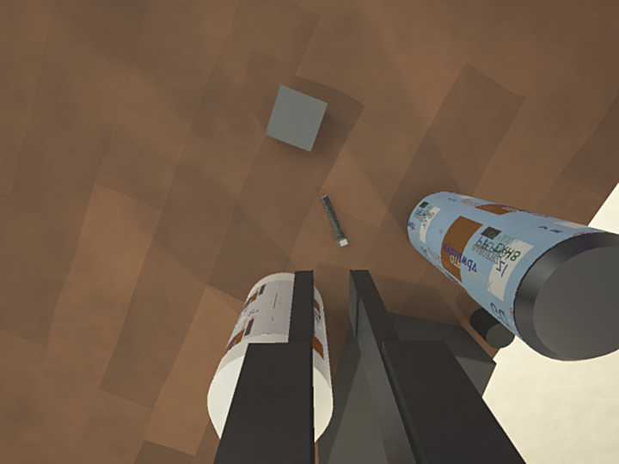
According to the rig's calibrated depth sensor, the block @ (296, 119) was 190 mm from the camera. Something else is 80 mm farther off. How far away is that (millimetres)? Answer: 270 mm
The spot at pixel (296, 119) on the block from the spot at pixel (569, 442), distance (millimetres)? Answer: Approx. 1521 mm
